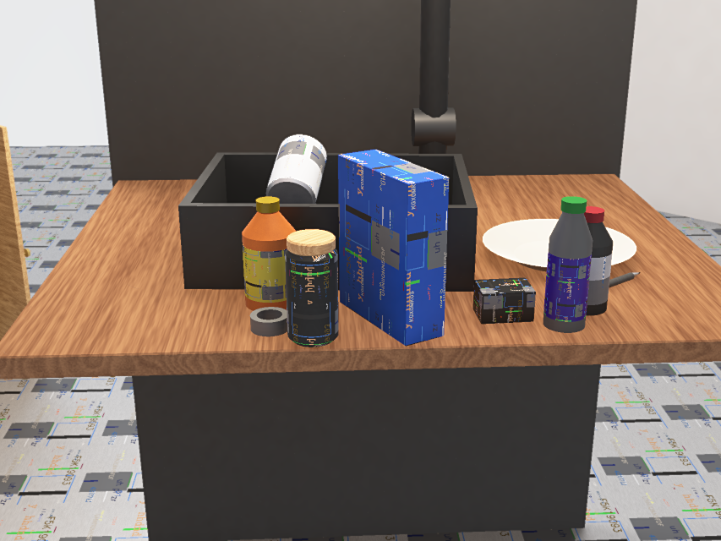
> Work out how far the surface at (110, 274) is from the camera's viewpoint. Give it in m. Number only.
1.345
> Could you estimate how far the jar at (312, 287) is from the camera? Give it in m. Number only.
1.082
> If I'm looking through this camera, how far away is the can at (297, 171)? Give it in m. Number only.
1.349
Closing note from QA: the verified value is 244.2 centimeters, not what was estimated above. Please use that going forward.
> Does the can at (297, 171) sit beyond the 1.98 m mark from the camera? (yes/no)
Yes
